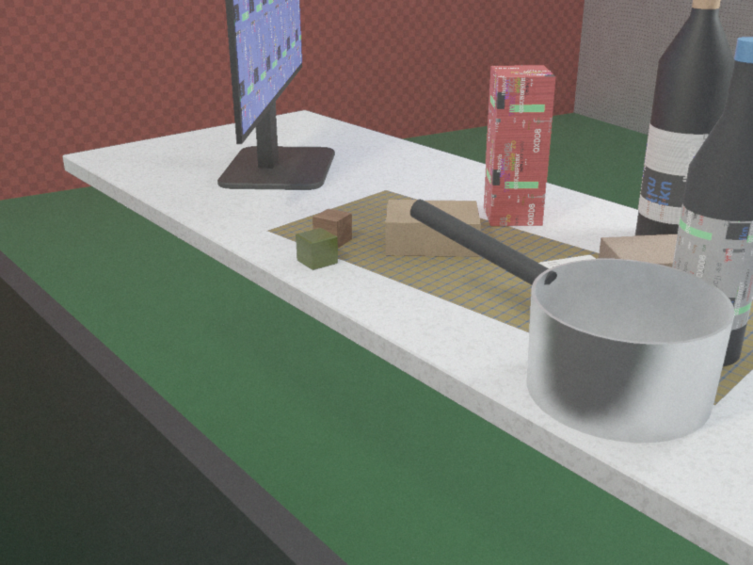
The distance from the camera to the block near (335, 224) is 105.6 cm.
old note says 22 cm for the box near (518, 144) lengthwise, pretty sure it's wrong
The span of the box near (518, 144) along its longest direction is 21.4 cm.
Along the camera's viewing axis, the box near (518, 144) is 109 cm out.
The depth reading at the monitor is 117.3 cm.
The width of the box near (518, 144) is 8.4 cm.
